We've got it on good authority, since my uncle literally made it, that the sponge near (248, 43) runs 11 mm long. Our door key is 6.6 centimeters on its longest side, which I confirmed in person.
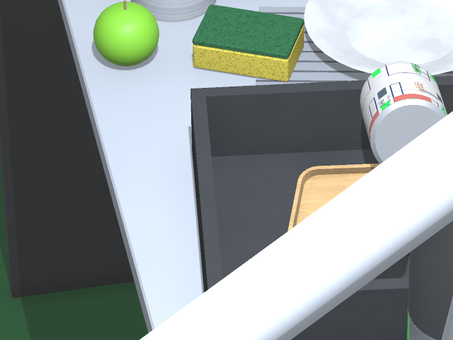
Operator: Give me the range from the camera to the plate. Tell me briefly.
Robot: Looks like 322 centimeters.
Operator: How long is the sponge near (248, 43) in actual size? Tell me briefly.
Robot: I think there's been a mix-up: it looks like 11 centimeters, not 11 mm.
